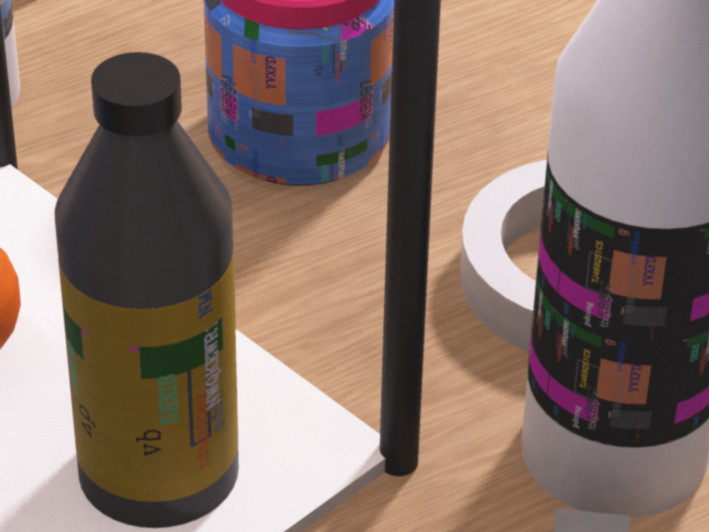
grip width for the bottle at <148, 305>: 61 millimetres
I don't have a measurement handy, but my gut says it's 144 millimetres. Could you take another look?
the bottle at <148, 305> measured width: 61 millimetres
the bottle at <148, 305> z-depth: 804 millimetres
